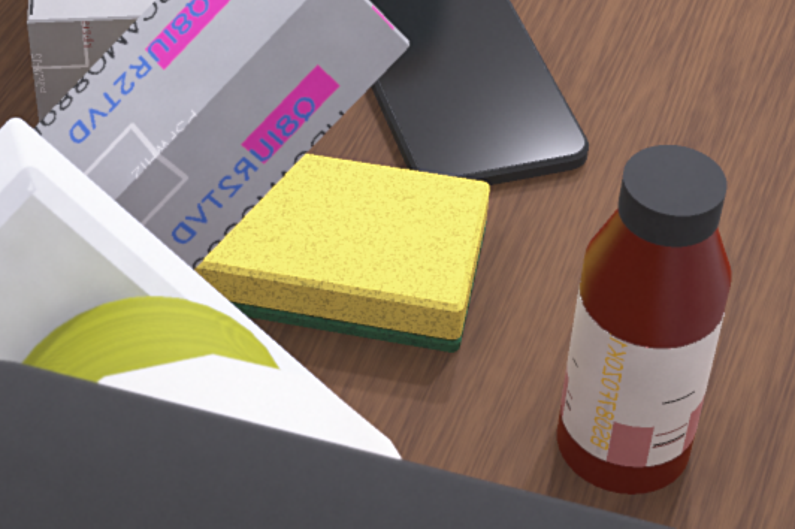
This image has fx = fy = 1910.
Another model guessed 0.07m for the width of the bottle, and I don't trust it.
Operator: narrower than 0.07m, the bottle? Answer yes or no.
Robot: Yes
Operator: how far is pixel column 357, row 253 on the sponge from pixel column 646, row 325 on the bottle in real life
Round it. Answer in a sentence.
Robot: Pixel column 646, row 325 on the bottle and pixel column 357, row 253 on the sponge are 0.13m apart.
